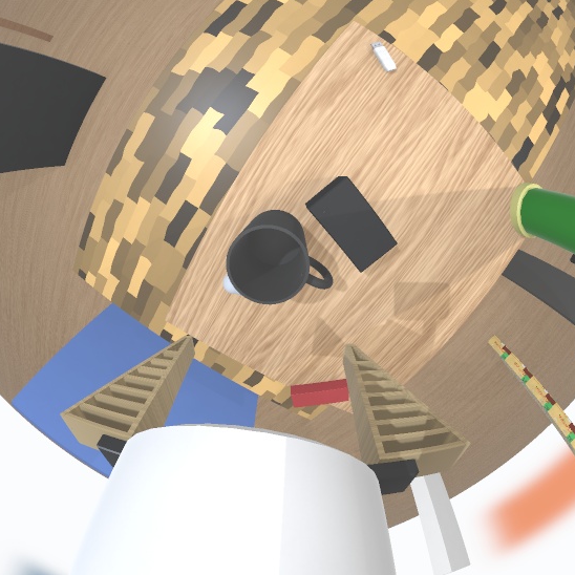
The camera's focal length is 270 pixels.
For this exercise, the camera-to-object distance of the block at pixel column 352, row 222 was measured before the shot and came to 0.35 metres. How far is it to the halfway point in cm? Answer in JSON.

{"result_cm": 17.5}

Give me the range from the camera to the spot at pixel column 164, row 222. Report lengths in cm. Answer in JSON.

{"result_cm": 43.5}

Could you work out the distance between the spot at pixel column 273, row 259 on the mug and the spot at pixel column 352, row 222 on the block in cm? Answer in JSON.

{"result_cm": 15.5}

